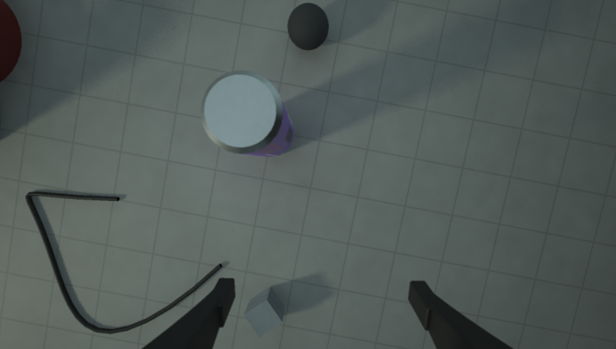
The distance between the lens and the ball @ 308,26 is 25 cm.
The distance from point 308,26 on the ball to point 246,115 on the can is 14.3 cm.
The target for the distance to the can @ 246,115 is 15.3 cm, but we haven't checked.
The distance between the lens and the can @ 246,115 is 16.2 cm.
